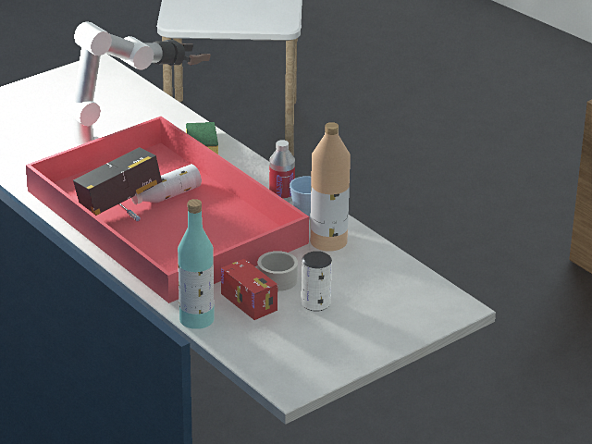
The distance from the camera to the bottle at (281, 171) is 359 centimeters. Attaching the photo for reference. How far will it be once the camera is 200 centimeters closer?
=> 159 centimeters
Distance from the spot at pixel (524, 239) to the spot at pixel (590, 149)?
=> 36 centimeters
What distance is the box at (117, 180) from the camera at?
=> 352 centimeters
